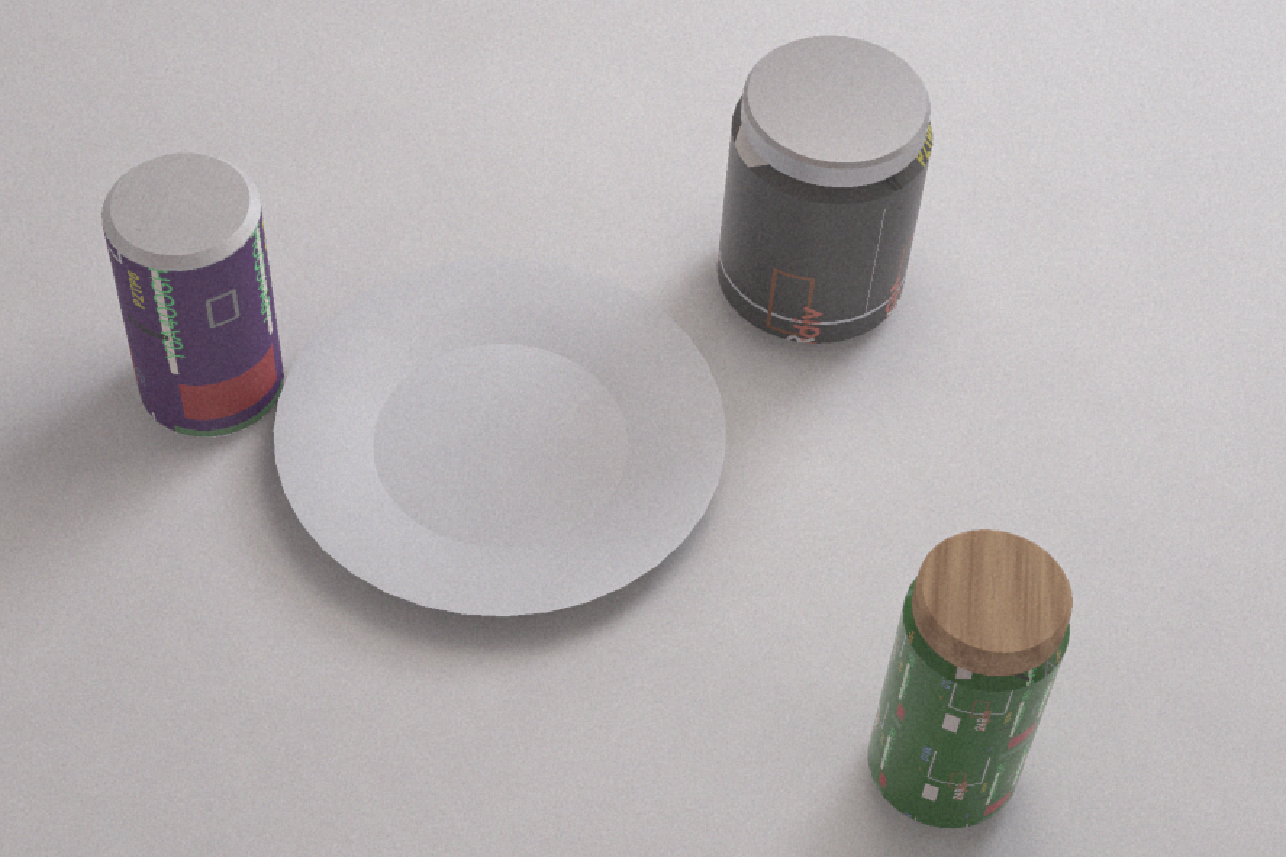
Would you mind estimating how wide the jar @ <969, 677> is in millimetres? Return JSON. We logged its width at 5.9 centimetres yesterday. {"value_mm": 59}
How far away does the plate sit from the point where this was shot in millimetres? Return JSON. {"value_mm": 1028}
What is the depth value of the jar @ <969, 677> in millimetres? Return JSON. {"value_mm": 828}
